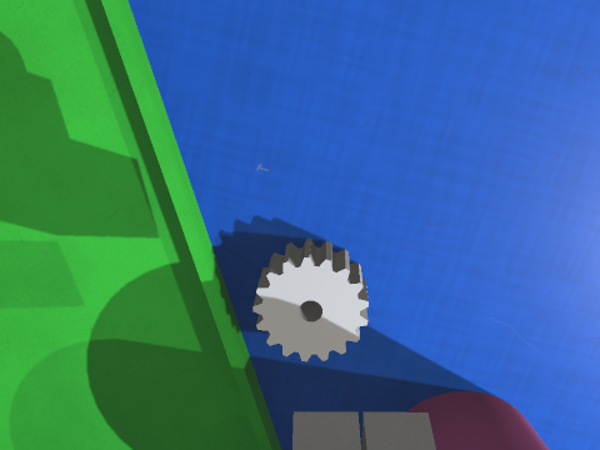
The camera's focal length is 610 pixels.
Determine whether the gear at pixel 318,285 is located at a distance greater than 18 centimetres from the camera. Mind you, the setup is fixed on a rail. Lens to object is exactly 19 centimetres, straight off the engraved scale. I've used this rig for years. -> Yes
